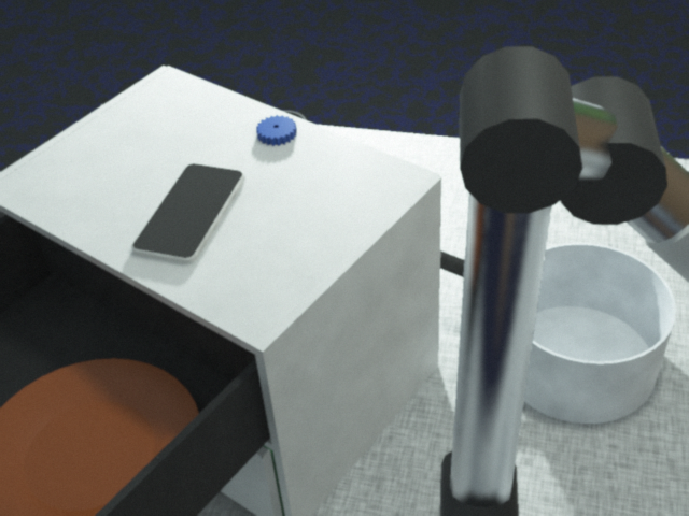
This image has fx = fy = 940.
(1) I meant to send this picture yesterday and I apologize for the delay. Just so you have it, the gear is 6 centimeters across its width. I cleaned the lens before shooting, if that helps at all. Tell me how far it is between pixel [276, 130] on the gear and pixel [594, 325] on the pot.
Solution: approximately 66.8 centimeters
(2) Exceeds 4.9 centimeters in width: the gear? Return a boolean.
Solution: true
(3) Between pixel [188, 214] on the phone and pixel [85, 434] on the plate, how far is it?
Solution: approximately 32.9 centimeters
